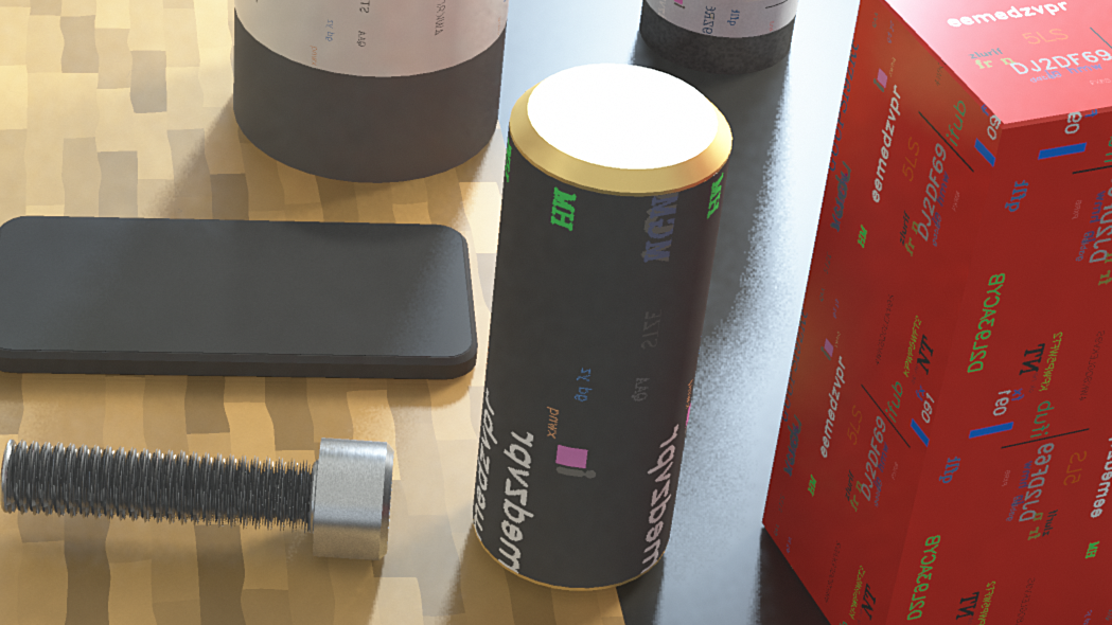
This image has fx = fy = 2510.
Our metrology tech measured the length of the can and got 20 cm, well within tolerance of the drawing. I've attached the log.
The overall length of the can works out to 20 cm.
